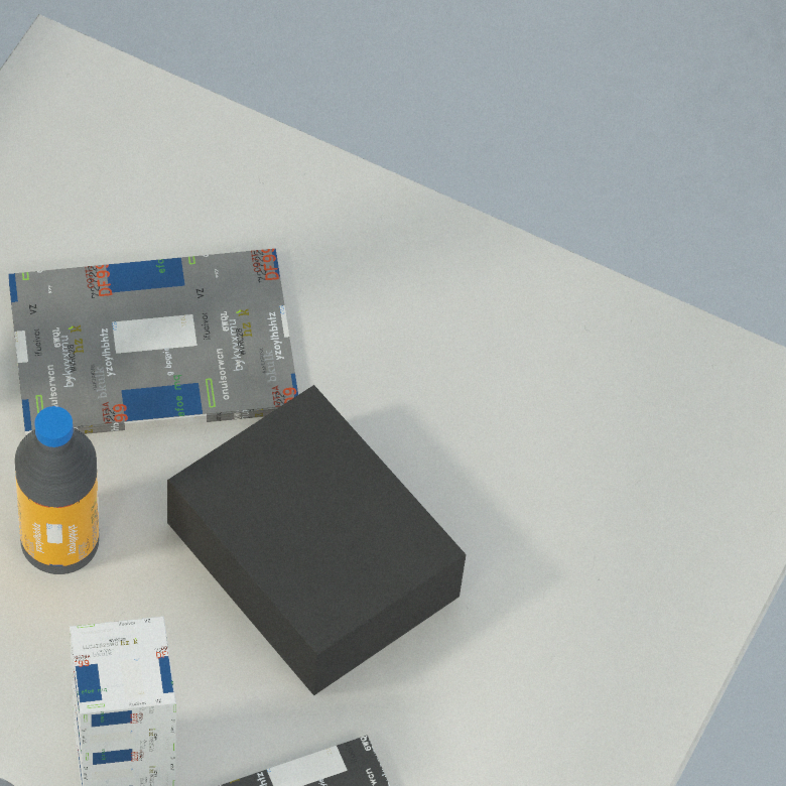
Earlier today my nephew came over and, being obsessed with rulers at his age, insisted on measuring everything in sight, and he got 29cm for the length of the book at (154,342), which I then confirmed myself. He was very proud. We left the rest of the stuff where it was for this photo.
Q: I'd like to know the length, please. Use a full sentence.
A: The span of the book at (154,342) along its longest direction is 29cm.
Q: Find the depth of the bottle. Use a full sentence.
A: The camera depth at the bottle is 346cm.
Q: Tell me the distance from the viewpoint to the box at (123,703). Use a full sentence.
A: The camera is separated from the box at (123,703) by 326cm.
